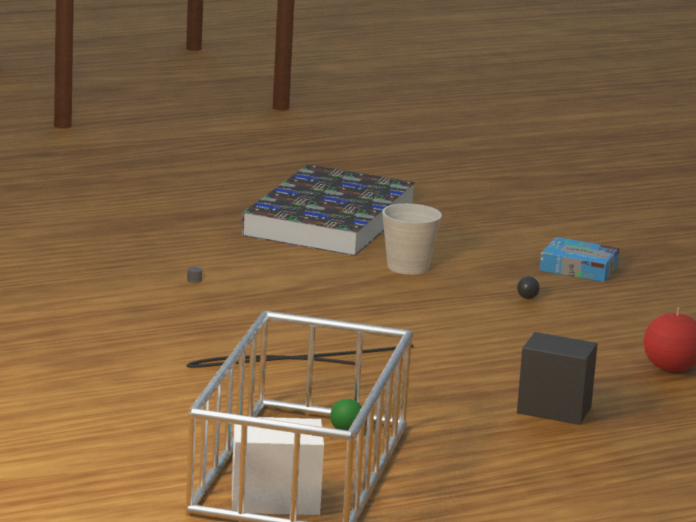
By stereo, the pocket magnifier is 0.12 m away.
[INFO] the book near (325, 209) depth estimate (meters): 3.4
